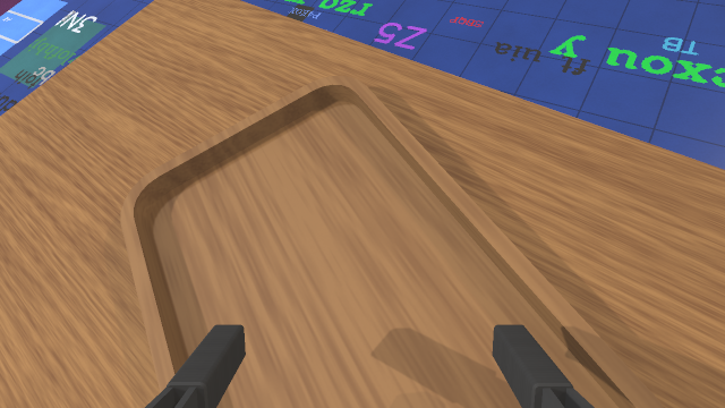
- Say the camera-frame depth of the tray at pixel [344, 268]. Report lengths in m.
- ~0.171 m
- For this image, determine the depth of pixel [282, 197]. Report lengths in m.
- ~0.197 m
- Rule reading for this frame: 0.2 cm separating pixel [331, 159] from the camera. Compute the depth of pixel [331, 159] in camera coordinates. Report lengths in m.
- I think there's been a mix-up: it looks like 0.204 m, not 0.2 cm.
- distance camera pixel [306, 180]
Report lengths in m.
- ~0.2 m
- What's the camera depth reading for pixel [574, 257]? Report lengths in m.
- ~0.157 m
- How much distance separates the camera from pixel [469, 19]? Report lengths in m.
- ~0.244 m
